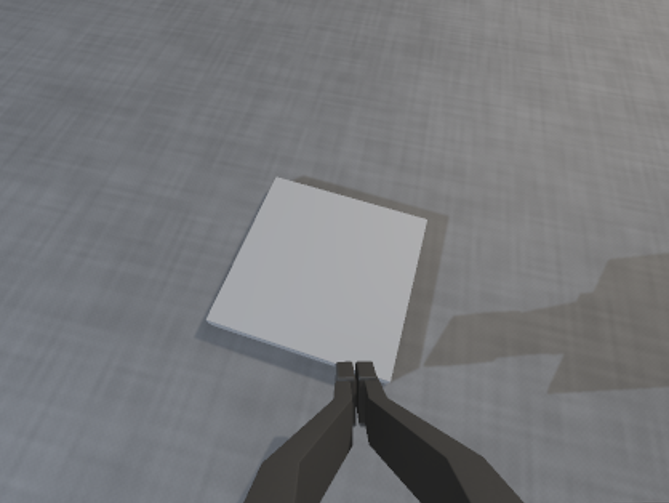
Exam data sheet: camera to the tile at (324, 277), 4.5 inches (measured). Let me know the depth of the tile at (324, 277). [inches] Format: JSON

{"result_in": 4.5}

